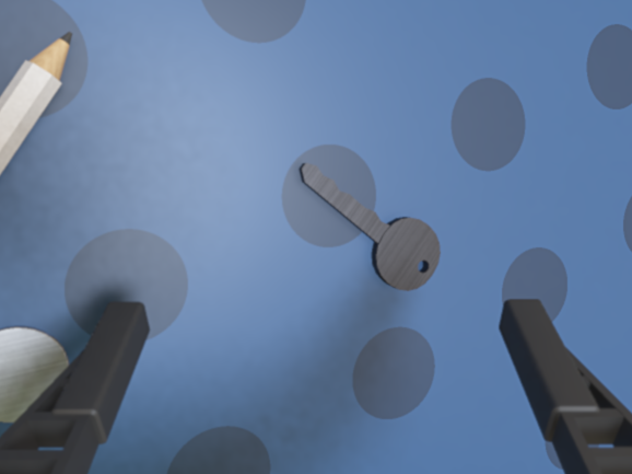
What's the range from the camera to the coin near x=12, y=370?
5in or so.

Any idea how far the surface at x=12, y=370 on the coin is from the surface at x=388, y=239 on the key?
Somewhere around 4in.

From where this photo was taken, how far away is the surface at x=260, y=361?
Approximately 6in.

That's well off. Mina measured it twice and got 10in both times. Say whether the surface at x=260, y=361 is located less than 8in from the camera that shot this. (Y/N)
N

